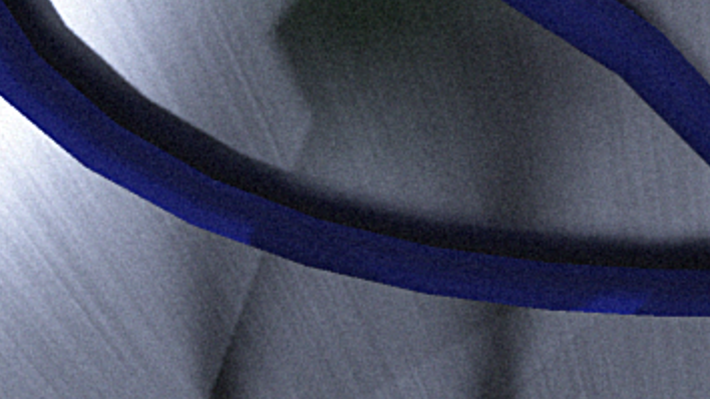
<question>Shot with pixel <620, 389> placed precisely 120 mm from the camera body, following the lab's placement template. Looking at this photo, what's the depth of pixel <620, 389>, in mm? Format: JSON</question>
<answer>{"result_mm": 120}</answer>
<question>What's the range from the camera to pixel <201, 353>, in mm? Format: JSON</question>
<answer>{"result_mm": 116}</answer>
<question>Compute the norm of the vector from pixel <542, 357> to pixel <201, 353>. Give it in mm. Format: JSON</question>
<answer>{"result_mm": 45}</answer>
